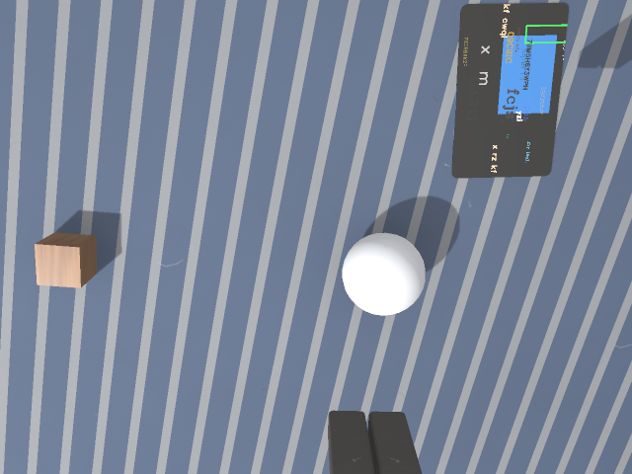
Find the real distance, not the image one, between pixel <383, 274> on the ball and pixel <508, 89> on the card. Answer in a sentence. The distance from pixel <383, 274> on the ball to pixel <508, 89> on the card is 11.6 cm.
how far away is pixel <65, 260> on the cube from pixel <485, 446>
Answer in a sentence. As the crow flies, pixel <65, 260> on the cube to pixel <485, 446> is 27.1 cm.
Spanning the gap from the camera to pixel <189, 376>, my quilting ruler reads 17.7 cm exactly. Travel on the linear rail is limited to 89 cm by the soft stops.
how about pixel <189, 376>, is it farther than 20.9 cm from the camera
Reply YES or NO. NO
